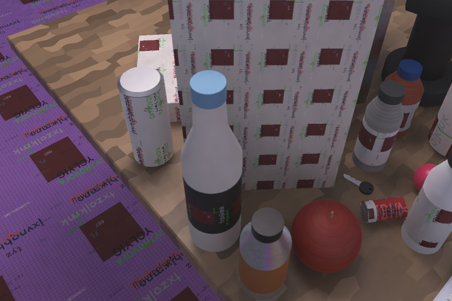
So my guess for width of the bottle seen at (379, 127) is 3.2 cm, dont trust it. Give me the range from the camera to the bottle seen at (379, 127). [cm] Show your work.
Real span ≈ 4.4 cm
Edges: (362, 120), (397, 132)
Apparent span = √((397 - 362)² + (132 - 120)²) = 37 px
Focal length ≈ 440 px
Distance = focal length · real span / apparent span = 440 · 4.4 / 37 = 52.3 cm
